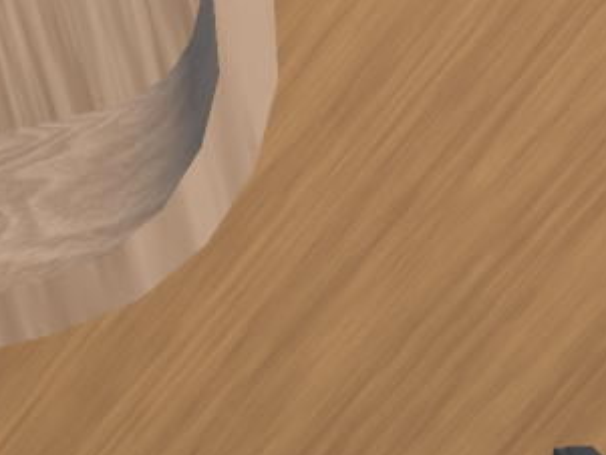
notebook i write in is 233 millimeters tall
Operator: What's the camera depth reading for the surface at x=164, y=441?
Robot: 184 millimeters.
